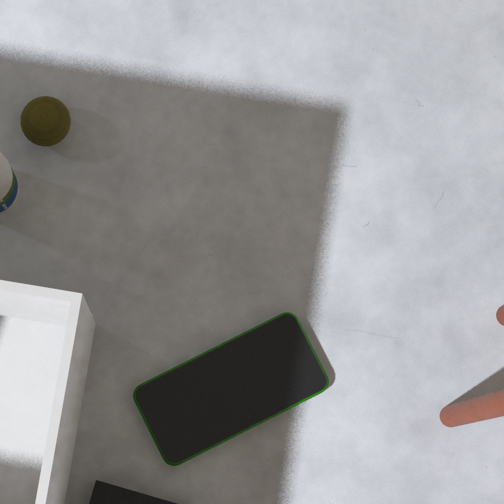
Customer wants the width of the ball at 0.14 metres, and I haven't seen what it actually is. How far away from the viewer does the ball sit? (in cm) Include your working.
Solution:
True size ≈ 4.2 cm
Endpoints: (20, 121), (70, 121)
Size in pixels = 70 − 20 = 50 px
Focal length ≈ 1680 px
Distance = focal length × true size ÷ size in pixels = 1680 × 4.2 ÷ 50 = 141.1 cm
